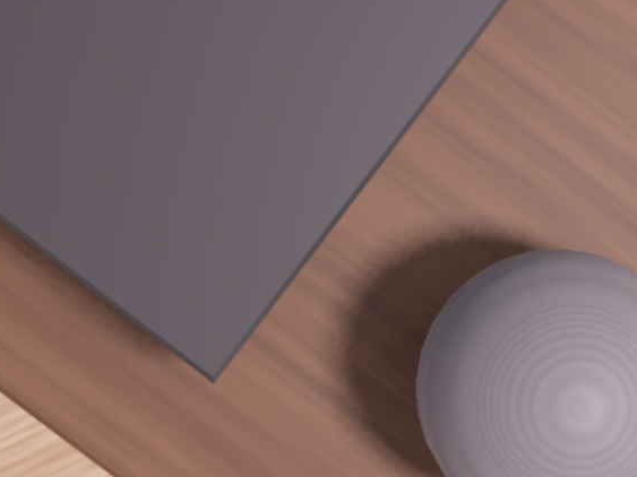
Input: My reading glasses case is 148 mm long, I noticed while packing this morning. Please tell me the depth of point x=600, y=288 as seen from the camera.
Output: 256 mm
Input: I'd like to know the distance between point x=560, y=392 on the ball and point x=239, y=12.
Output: 67 mm
